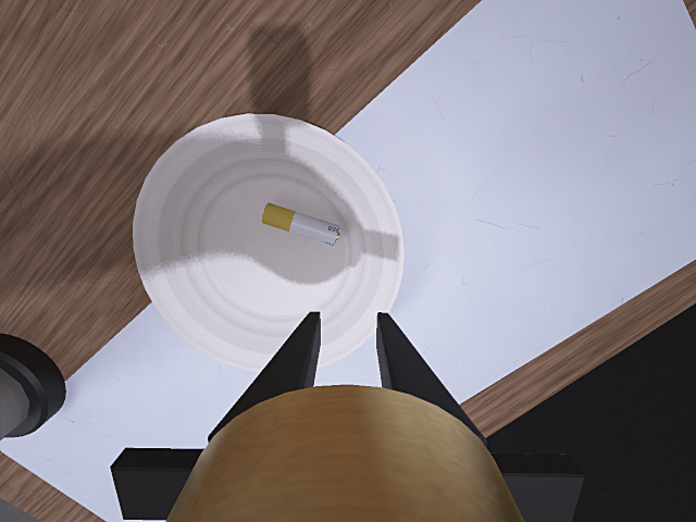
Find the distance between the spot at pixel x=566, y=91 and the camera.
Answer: 7.8 in
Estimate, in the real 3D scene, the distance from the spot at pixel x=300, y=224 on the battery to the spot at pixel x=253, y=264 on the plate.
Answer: 2 in
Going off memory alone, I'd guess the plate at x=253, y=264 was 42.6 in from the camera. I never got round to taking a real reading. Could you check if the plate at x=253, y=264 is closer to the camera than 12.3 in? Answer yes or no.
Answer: yes
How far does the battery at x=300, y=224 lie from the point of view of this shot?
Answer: 8.2 in
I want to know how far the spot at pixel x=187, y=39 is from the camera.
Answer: 7.6 in
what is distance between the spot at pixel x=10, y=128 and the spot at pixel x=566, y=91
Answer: 14 in
